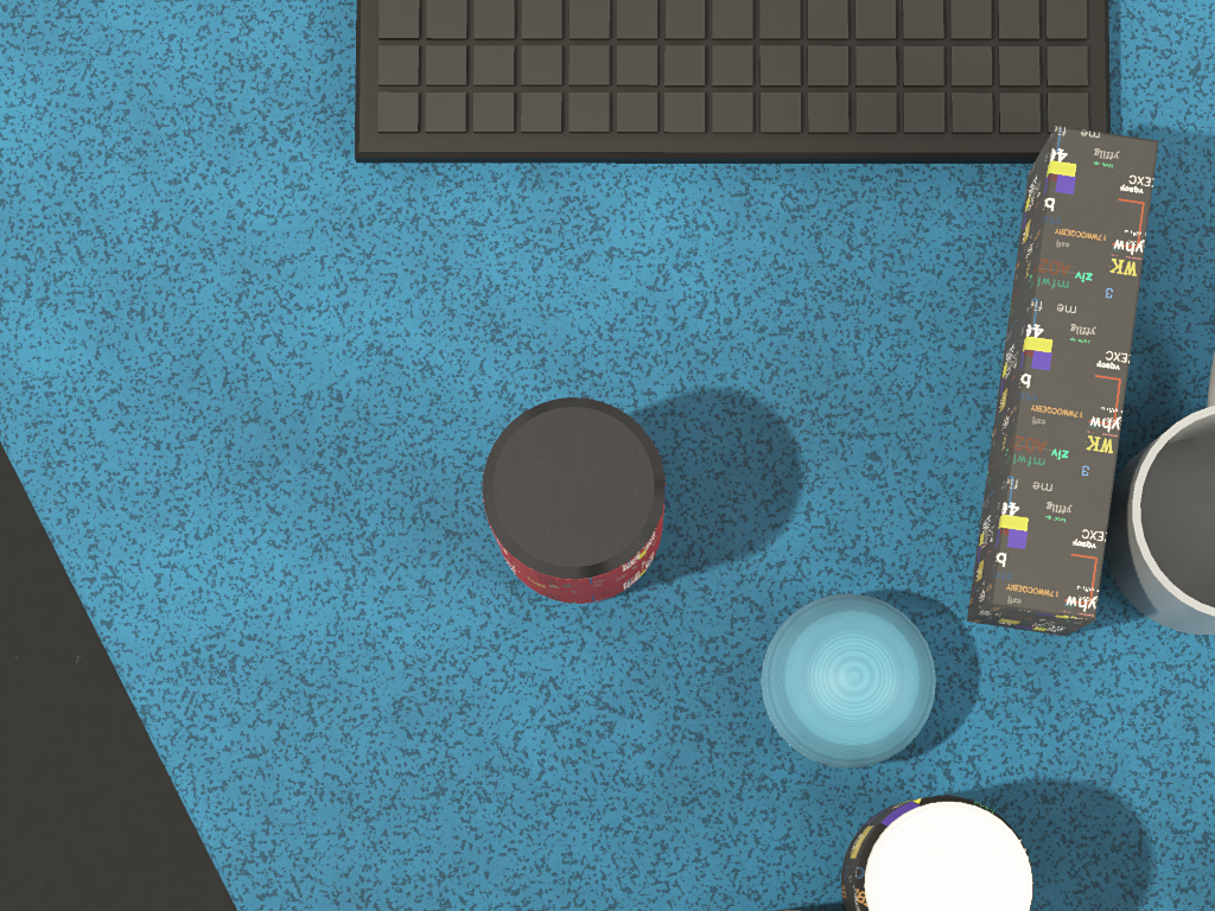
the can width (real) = 2.6 in
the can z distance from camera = 45.7 in
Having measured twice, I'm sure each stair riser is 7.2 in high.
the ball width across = 2.6 in
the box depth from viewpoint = 47.3 in
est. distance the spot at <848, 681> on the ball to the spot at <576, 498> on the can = 5.2 in
